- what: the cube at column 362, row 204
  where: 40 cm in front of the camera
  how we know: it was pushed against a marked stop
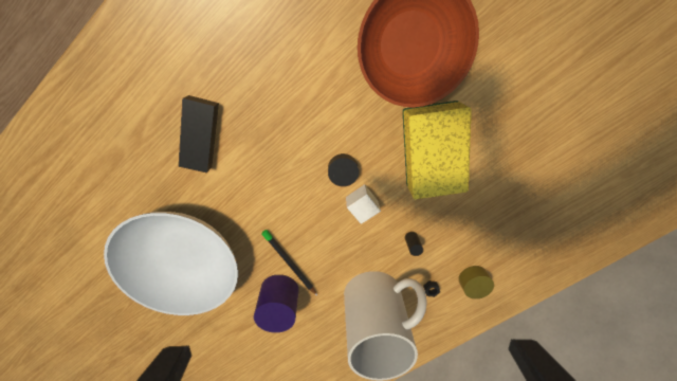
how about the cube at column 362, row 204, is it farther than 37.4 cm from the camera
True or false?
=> True
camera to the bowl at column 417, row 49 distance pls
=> The distance from the camera to the bowl at column 417, row 49 is 34.8 cm.
